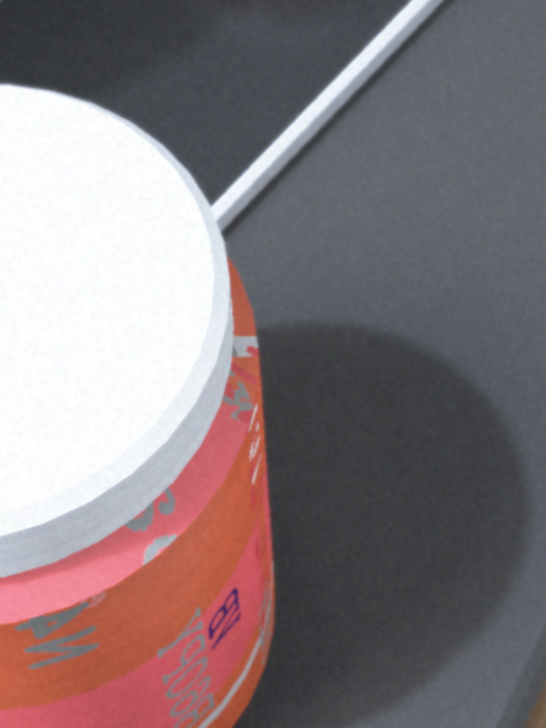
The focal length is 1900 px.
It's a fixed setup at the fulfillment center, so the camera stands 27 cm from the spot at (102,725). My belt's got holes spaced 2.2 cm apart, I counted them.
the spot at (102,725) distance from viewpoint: 27 cm
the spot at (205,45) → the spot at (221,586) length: 15 cm
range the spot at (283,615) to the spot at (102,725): 6 cm
